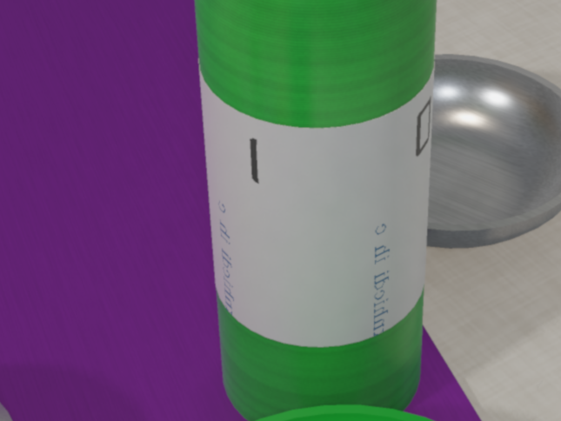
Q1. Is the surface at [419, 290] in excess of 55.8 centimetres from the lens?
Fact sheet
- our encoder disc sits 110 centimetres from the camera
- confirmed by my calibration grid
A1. no

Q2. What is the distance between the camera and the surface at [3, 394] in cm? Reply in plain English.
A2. Approximately 47.5 centimetres.

